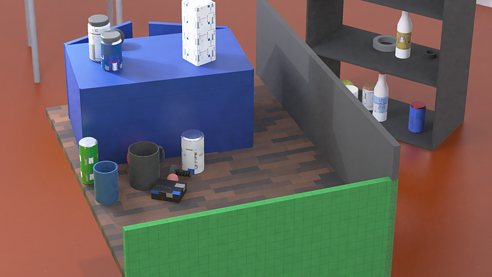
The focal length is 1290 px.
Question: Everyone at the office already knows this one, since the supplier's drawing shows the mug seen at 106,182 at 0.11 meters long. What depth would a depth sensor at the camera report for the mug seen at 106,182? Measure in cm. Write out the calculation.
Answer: Physical size = 11.0 cm (from the question)
Edge pixels: (105, 160), (106, 204)
Apparent size = √((106 − 105)² + (204 − 160)²) = 44 px
Depth = focal length × physical size ÷ apparent size = 1290 × 11.0 ÷ 44 = 322.5 cm
